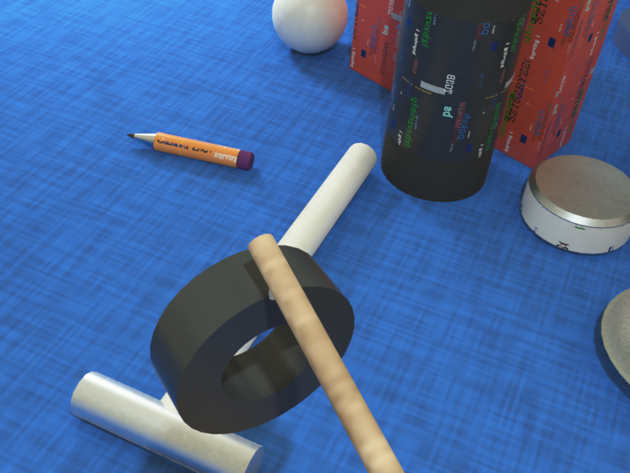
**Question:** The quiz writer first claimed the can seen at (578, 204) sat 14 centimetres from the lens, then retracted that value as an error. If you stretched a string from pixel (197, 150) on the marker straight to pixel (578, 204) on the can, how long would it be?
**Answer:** I'd say 29.7 centimetres.

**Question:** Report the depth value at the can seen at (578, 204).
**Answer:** It's roughly 58.9 centimetres from the lens.

